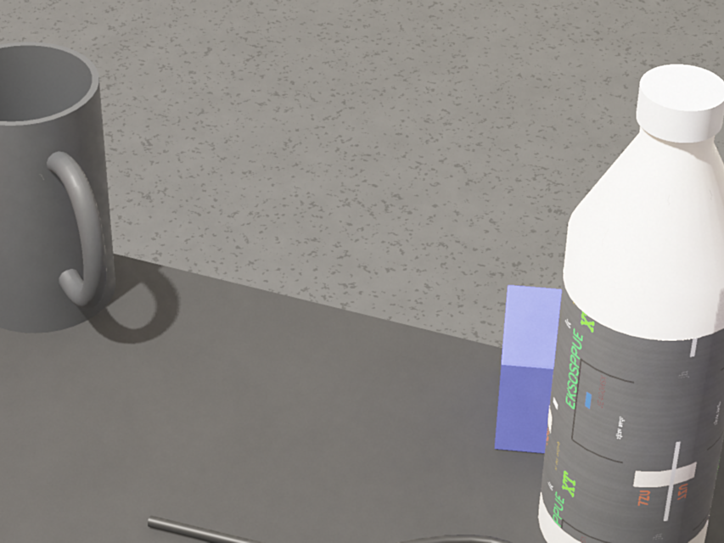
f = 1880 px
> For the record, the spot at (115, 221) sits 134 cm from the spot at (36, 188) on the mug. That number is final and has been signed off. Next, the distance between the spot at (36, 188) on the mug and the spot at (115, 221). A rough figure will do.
134 cm
